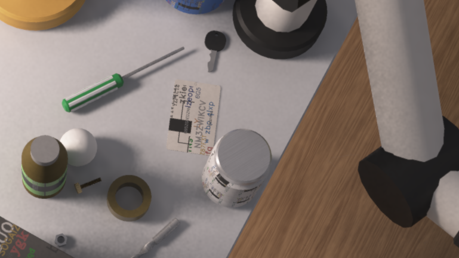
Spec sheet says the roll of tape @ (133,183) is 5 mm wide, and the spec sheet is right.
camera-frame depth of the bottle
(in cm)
Around 139 centimetres.

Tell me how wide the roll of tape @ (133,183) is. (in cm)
That 5 mm doesn't fit this picture. I'd estimate 5 centimetres.

